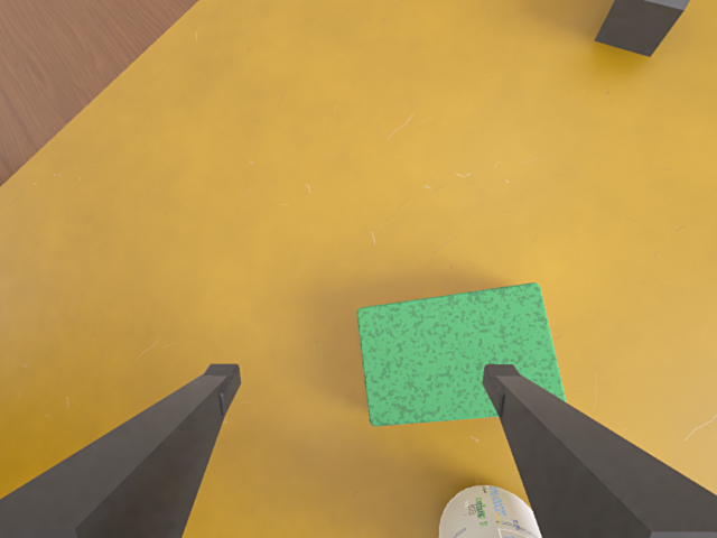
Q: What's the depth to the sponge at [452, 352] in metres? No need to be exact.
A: 0.19 meters.
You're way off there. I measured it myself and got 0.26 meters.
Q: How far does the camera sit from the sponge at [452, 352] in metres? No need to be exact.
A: 0.26 meters.
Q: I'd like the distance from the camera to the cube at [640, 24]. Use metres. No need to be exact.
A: 0.28 meters.
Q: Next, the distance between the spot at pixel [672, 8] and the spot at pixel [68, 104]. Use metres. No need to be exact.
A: 2.13 meters.
